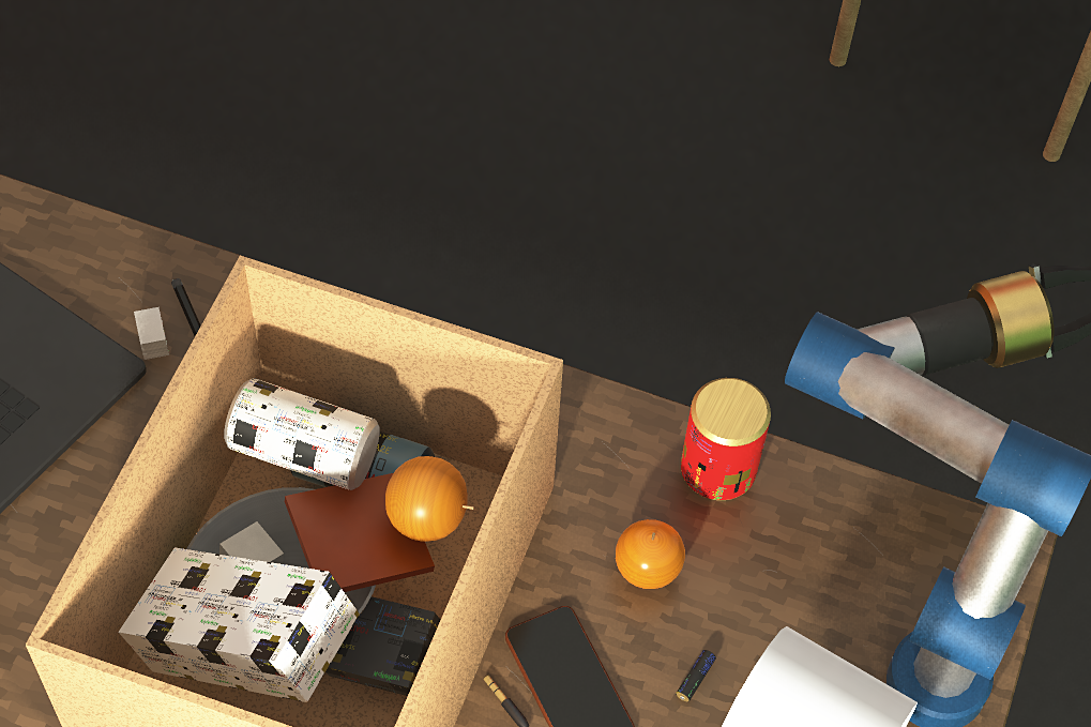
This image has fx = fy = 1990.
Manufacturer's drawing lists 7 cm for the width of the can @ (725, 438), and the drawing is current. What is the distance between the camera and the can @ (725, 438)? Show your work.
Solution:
Physical span = 7.0 cm (given)
Opposite edges: (686, 429), (763, 448)
Span in pixels = √((763 - 686)² + (448 - 429)²) = 79 px
Depth = focal length × physical span / span in pixels = 1990 × 7.0 / 79 = 176.3 cm
